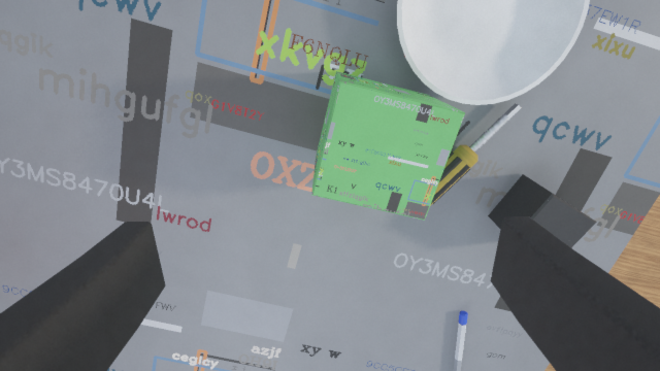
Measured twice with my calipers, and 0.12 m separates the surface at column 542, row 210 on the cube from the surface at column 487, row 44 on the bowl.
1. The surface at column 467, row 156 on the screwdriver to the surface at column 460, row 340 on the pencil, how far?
0.183 m
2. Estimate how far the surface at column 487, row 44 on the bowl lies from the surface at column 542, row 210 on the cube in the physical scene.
0.12 m
